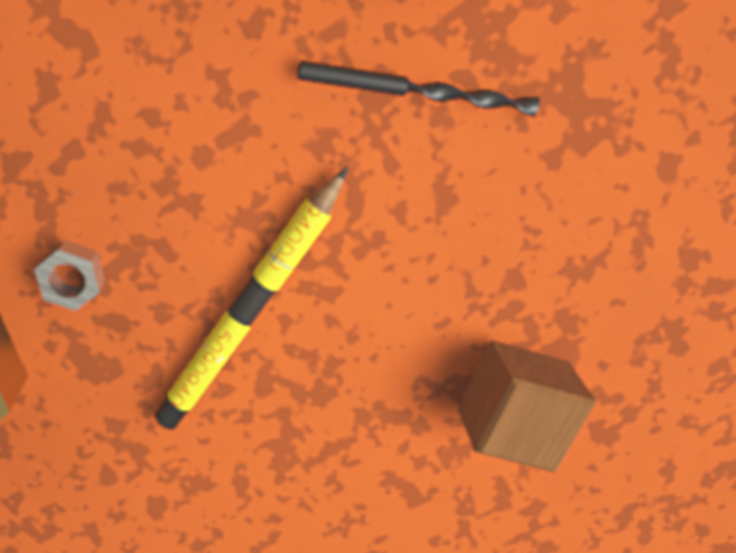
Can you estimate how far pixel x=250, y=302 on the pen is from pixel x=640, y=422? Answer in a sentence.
Between pixel x=250, y=302 on the pen and pixel x=640, y=422, the distance is 133 millimeters.
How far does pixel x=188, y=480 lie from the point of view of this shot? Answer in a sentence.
The z-distance from the camera to pixel x=188, y=480 is 250 millimeters.
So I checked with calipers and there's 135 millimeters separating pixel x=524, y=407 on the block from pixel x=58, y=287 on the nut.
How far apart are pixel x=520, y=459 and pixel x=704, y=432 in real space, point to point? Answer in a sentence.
The vector from pixel x=520, y=459 to pixel x=704, y=432 has a length of 73 millimeters.
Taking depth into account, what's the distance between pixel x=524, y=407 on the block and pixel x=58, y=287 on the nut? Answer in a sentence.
As the crow flies, pixel x=524, y=407 on the block to pixel x=58, y=287 on the nut is 135 millimeters.
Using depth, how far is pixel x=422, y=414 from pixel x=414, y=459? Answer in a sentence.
In the real scene, pixel x=422, y=414 and pixel x=414, y=459 are separated by 17 millimeters, point to point.
